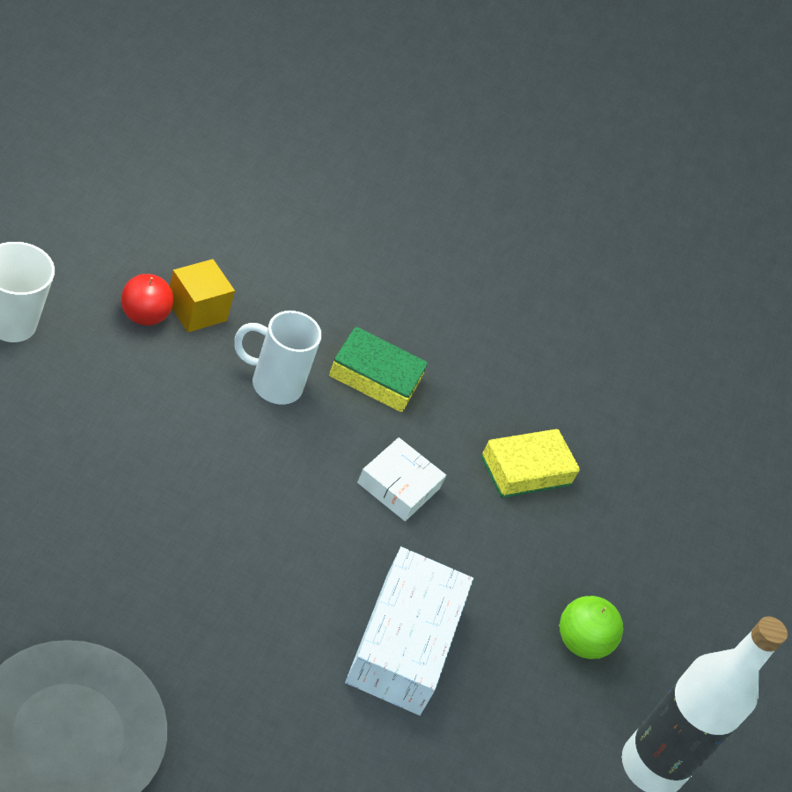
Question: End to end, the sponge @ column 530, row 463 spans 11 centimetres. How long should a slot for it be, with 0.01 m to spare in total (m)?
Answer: 0.12 m

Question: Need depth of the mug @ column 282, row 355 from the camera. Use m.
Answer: 1.82 m

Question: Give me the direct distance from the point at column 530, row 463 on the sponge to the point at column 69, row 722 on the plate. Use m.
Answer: 0.66 m

